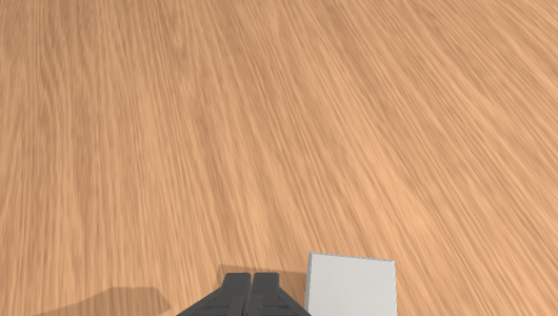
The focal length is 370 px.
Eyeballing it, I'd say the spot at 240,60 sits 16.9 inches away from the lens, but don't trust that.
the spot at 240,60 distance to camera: 9.6 inches.
